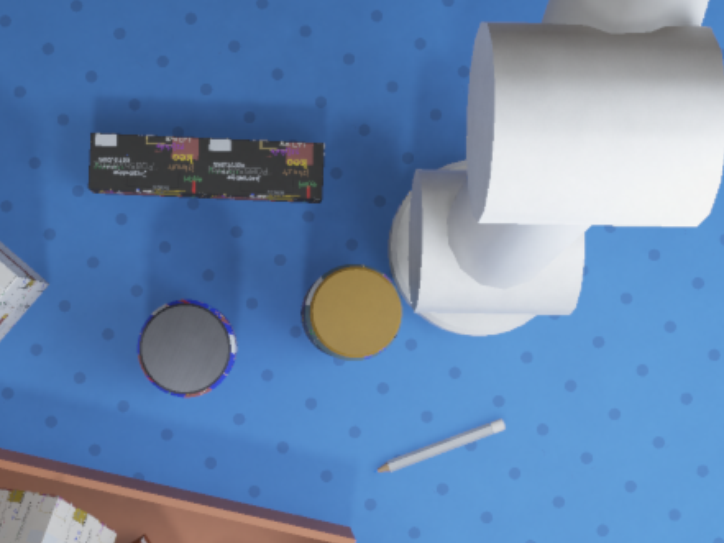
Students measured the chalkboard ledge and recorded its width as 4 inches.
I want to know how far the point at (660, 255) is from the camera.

49 inches.

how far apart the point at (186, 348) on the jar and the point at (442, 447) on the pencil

9.3 inches.

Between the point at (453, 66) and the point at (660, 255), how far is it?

8.7 inches.

